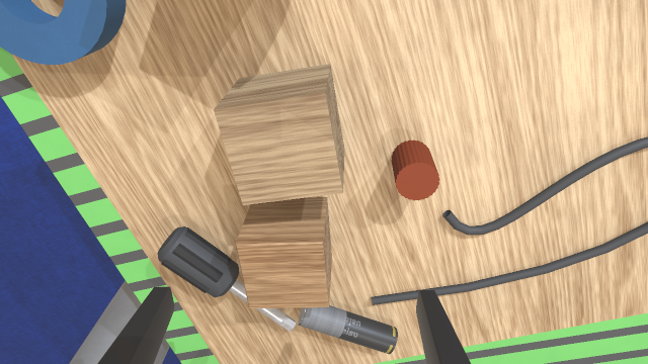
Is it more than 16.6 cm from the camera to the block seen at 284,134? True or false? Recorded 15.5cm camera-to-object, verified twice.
false

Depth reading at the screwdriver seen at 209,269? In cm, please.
21.4 cm

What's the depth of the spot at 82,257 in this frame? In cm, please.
108.4 cm

